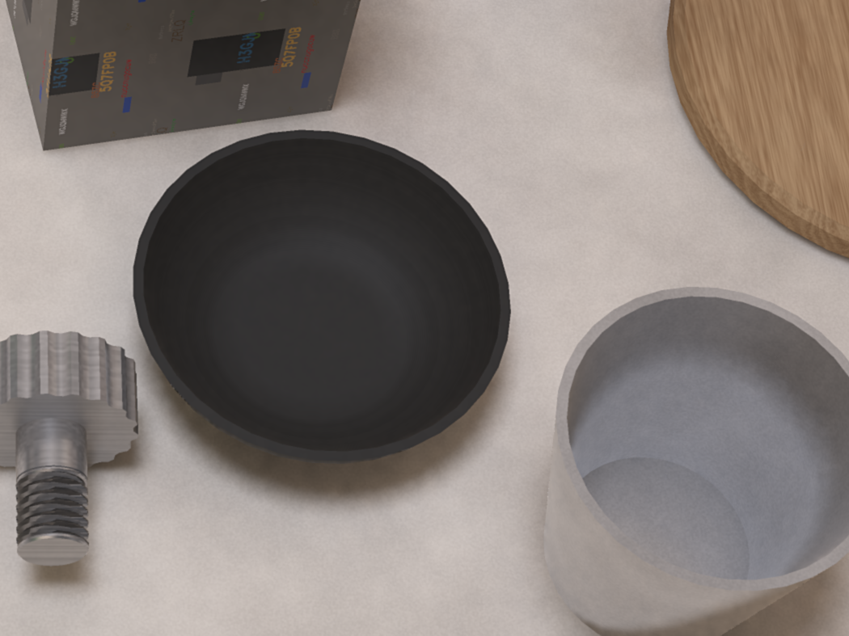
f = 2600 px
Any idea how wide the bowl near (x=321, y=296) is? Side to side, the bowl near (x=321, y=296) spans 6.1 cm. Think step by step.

True size ≈ 6.1 cm (from the question)
There's nothing to calculate: the width is 6.1 cm.
